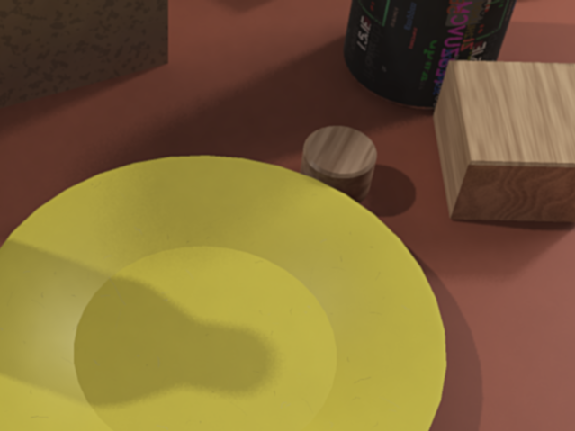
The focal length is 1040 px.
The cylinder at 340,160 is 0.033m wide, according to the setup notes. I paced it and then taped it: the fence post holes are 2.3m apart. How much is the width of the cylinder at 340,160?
0.033m

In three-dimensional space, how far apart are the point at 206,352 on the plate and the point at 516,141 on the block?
0.161m

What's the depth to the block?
0.442m

